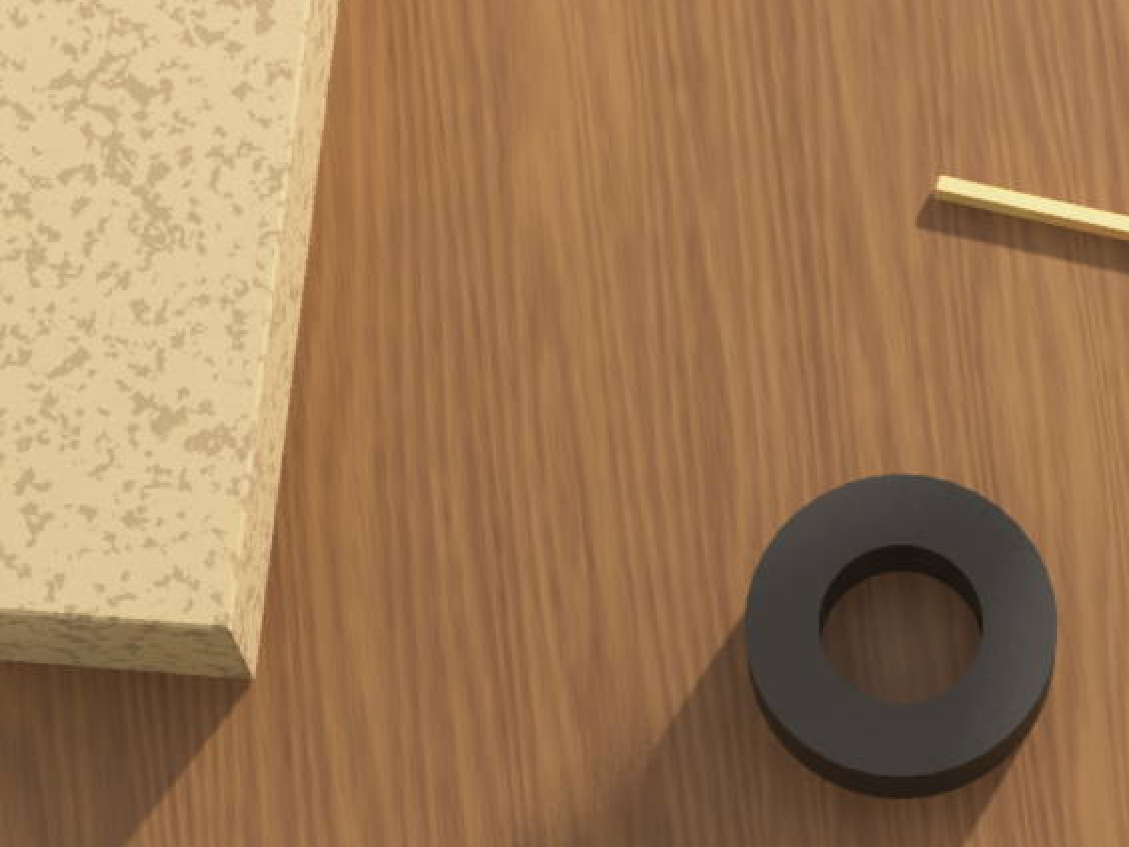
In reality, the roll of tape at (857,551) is 6 cm wide.
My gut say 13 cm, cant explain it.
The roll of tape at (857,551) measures 6 cm across.
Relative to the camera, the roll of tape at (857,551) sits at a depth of 99 cm.
